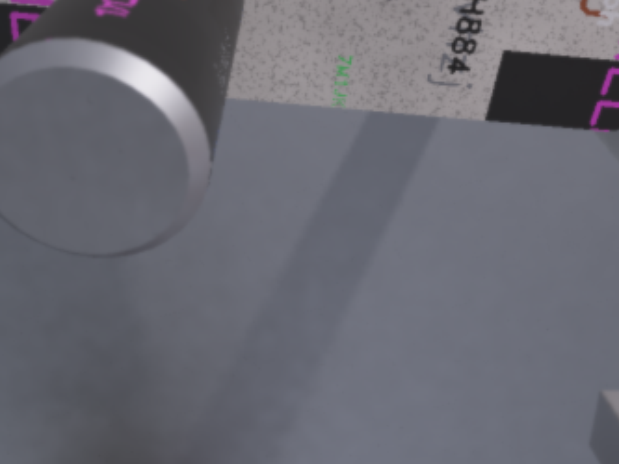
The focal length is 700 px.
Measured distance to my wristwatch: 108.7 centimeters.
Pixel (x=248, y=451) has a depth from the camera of 167 centimeters.
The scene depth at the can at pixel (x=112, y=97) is 13.7 centimeters.
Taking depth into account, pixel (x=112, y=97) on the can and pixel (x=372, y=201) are 115.4 centimeters apart.
